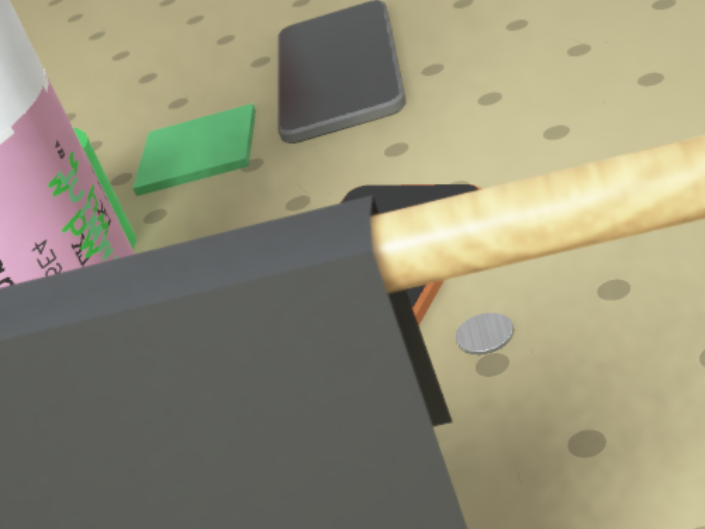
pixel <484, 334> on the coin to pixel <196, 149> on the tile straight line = 251 mm
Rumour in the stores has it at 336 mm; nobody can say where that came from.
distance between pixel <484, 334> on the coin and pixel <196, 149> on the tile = 251 mm
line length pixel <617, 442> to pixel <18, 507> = 210 mm
